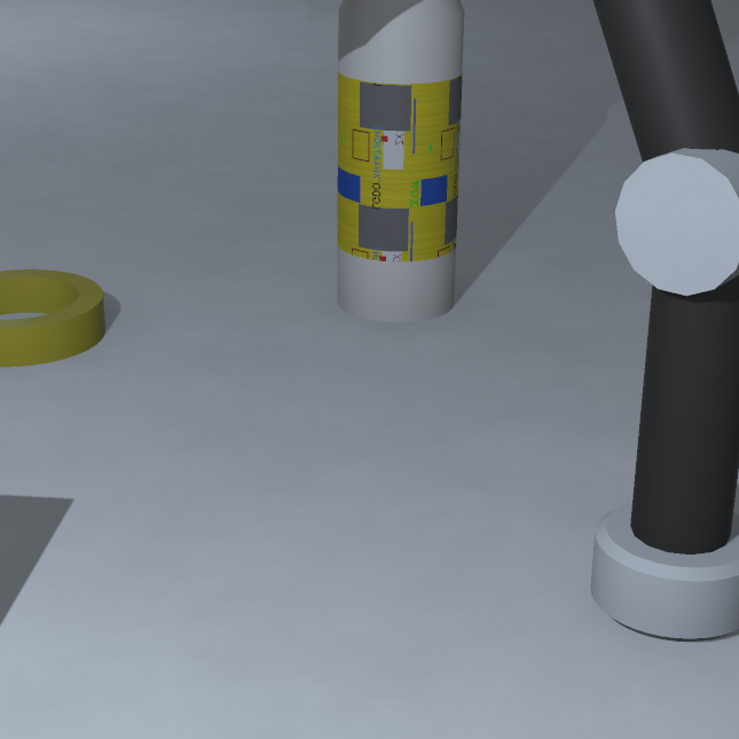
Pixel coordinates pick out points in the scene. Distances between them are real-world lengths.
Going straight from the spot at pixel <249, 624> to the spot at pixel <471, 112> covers 37 inches.
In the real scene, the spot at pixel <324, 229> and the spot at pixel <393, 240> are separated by 8 inches, point to point.
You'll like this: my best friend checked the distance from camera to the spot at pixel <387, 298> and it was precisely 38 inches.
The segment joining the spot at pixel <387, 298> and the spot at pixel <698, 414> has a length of 15 inches.
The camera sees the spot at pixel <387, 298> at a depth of 38 inches.
